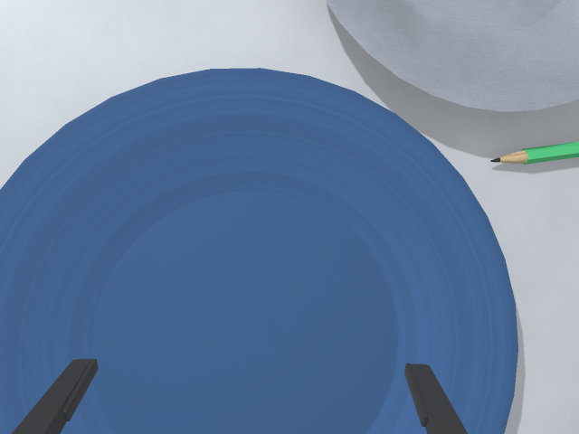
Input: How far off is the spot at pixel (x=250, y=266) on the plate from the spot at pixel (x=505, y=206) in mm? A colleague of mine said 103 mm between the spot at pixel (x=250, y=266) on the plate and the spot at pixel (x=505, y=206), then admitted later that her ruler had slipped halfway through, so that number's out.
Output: ~142 mm.
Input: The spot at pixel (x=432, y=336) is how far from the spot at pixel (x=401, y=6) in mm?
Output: ~170 mm.
